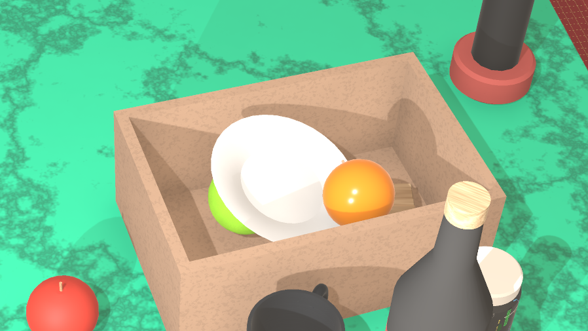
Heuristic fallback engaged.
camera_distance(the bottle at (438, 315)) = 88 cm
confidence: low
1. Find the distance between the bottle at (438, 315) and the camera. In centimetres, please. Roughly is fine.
~98 cm.
